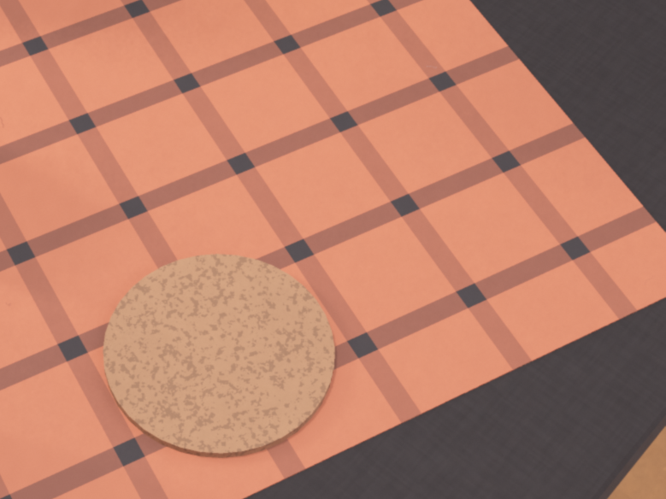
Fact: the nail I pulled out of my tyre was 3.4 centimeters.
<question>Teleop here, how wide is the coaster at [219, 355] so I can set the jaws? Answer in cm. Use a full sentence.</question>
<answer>In reality, the coaster at [219, 355] is 9.4 centimeters wide.</answer>
